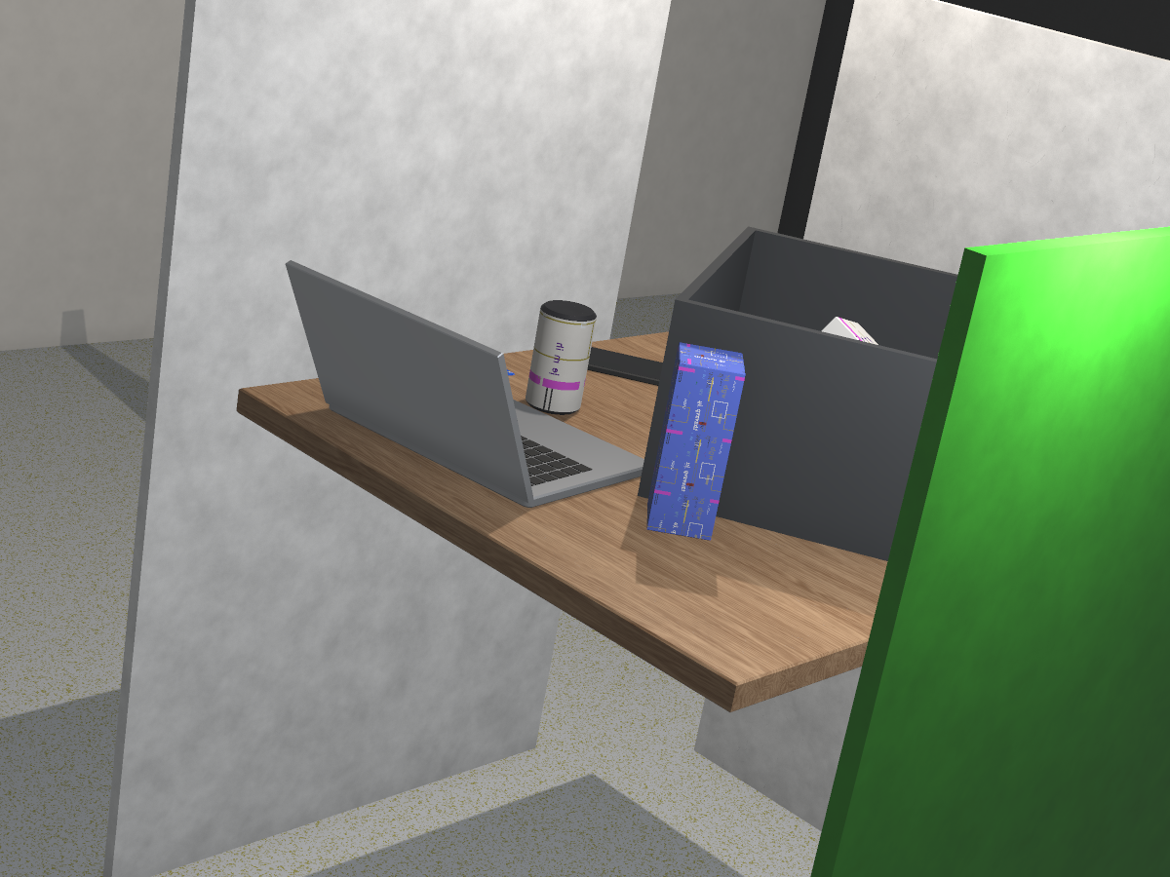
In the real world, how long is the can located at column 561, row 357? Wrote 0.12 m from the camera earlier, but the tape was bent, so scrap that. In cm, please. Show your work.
Distance ≈ 219.4 cm
Endpoints: (550, 413), (570, 301)
Span in the image = √((570 − 550)² + (413 − 301)²) = 114 px
Focal length ≈ 1890 px
Actual span = distance × span in the image / focal length = 219.4 × 114 / 1890 = 13.2 cm
